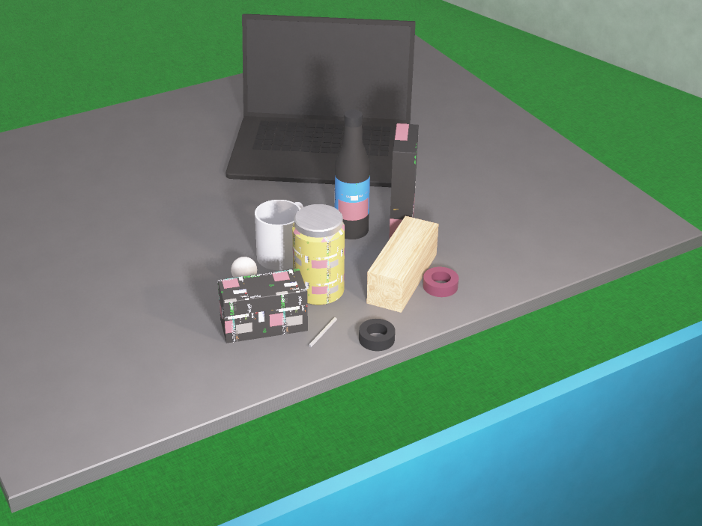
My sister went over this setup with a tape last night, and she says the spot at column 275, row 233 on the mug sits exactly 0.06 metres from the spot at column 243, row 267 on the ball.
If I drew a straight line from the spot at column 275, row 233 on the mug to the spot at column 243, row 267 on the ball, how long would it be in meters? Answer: 0.06
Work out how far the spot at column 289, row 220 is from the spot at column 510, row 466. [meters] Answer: 0.55
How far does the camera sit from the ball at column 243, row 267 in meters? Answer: 1.44
